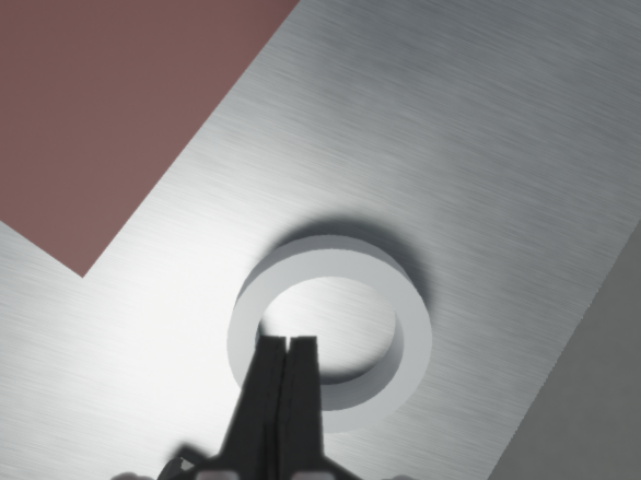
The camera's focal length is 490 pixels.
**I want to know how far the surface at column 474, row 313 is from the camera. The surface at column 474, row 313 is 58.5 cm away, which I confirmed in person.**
58.5 cm

